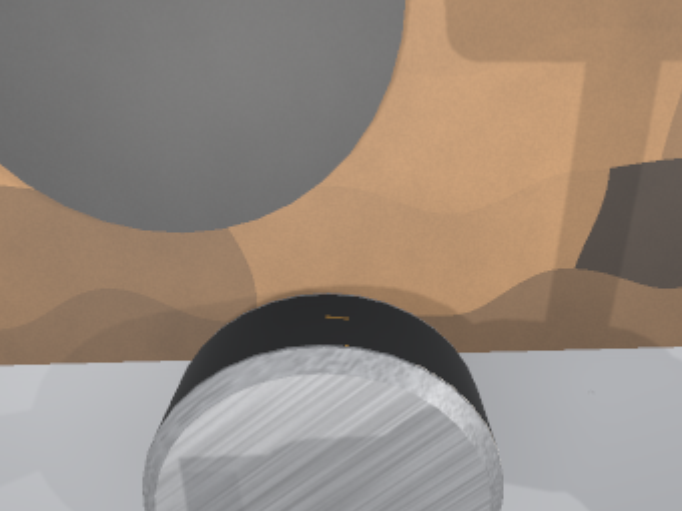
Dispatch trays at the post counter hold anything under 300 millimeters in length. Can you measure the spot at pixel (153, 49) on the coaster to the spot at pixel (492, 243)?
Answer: 90 millimeters
